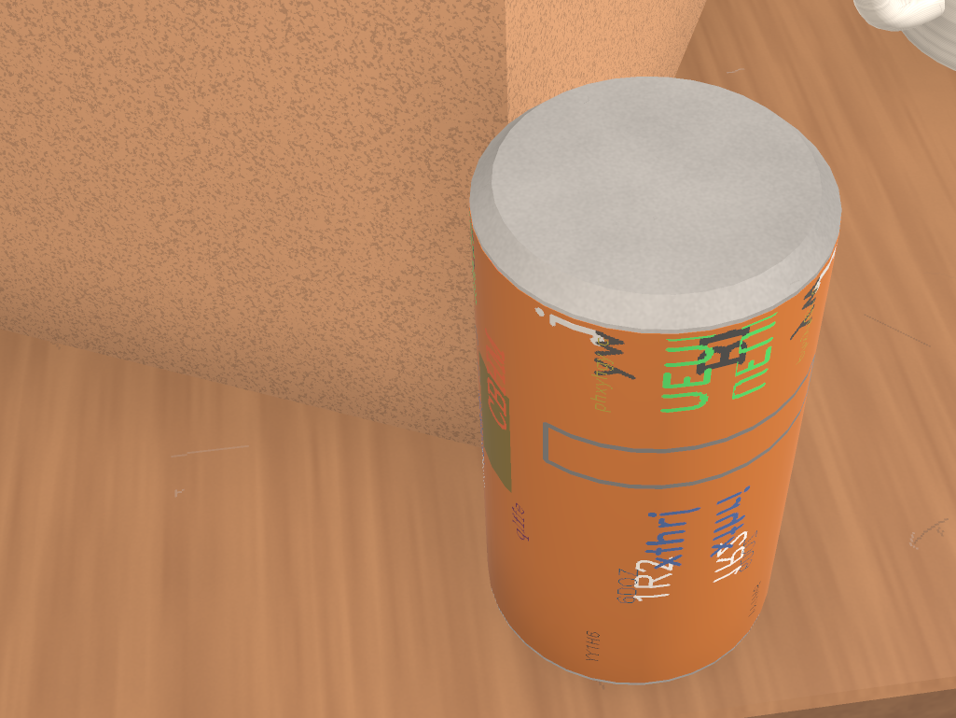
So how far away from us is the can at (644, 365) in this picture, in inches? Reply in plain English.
Depth: 9.8 inches.

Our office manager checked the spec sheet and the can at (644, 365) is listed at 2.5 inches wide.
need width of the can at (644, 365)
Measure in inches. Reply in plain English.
2.5 inches wide.

